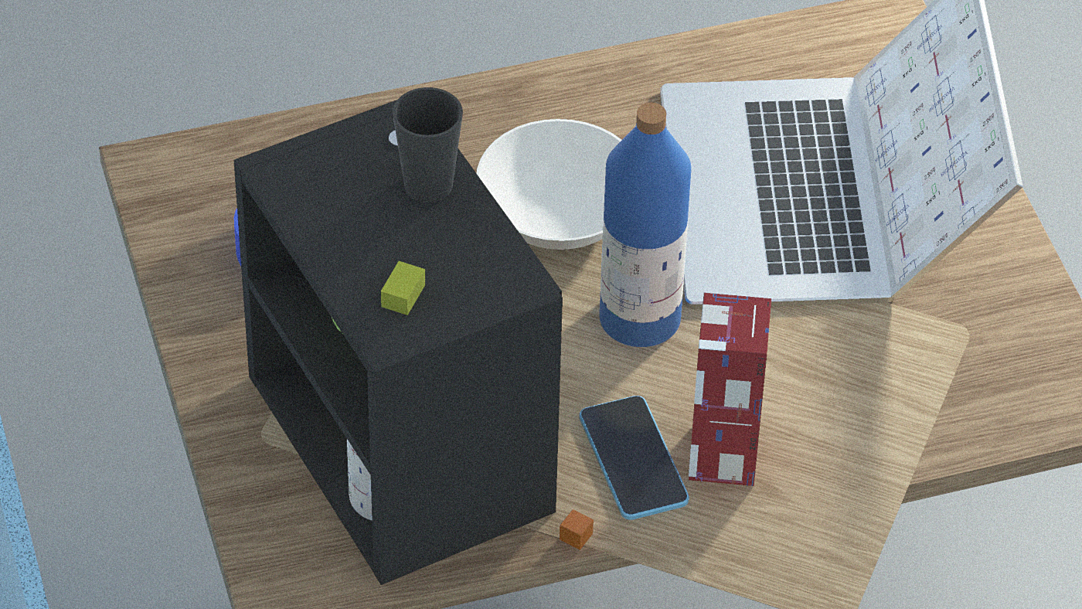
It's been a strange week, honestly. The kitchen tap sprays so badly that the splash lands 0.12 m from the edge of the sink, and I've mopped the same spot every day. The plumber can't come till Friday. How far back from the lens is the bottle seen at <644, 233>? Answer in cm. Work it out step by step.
Real size ≈ 8.6 cm
Opposite edges: (603, 222), (686, 227)
Apparent size = √((686 − 603)² + (227 − 222)²) = 83 px
Focal length ≈ 3510 px
Distance from the camera = focal length × real size ÷ apparent size = 3510 × 8.6 ÷ 83 = 363.7 cm
